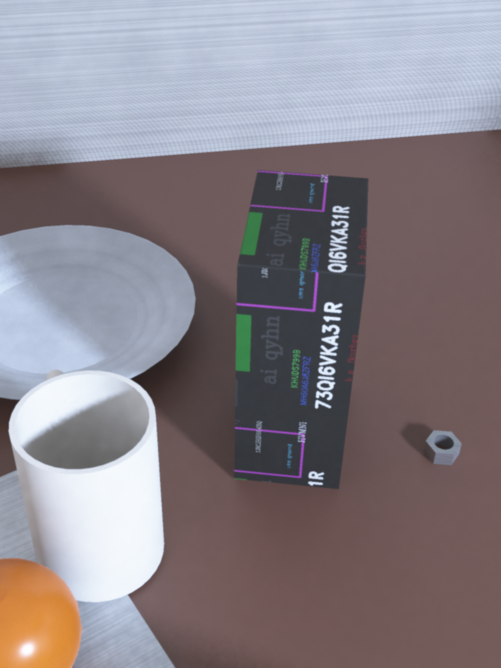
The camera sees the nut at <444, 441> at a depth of 22.8 in.
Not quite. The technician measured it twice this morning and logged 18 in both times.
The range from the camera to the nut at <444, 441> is 18 in.
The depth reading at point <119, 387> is 14.8 in.
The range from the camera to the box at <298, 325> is 14.7 in.
